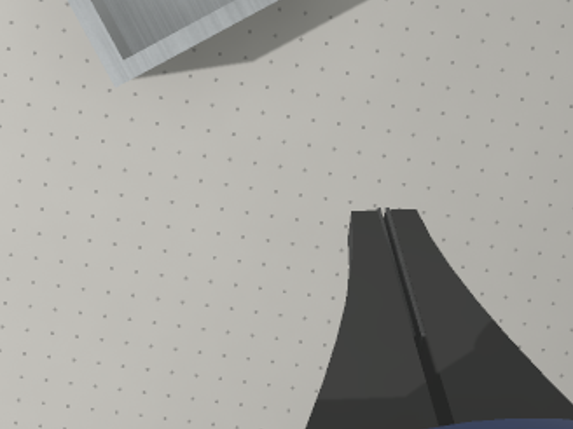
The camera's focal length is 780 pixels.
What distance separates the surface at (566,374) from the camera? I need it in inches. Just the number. 14.9
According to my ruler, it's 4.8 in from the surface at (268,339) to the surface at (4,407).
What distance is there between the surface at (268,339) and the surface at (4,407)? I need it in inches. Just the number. 4.8
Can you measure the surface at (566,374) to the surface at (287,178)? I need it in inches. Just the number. 6.2
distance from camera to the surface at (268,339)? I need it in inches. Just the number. 13.9
